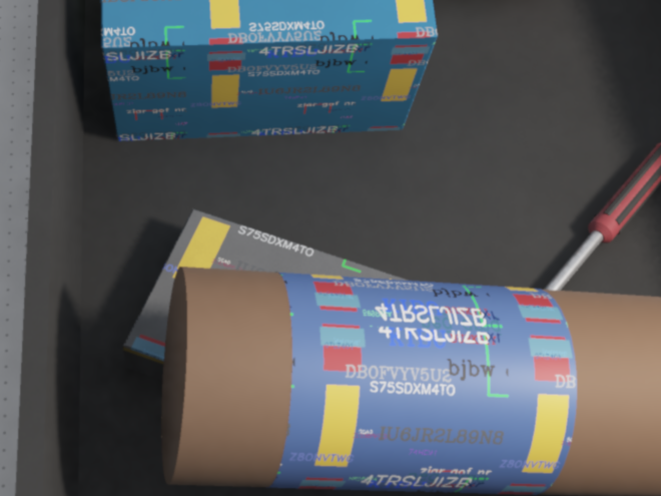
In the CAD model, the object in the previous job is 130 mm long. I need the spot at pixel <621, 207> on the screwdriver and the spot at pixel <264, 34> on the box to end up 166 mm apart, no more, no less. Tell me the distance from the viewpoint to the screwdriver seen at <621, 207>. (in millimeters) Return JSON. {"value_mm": 619}
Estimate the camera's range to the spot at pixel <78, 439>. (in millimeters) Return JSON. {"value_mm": 534}
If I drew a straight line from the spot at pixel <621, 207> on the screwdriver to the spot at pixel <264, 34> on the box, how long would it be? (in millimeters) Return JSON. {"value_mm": 217}
